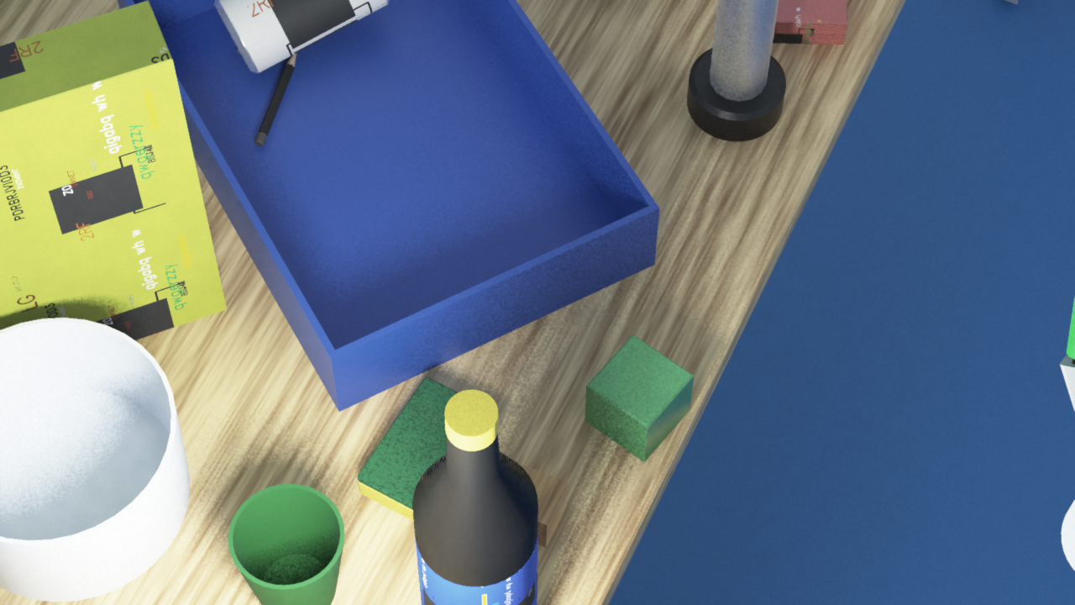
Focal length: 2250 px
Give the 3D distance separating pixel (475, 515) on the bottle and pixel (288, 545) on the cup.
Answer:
0.25 metres
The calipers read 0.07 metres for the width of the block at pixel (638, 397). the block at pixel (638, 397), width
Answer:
0.07 metres
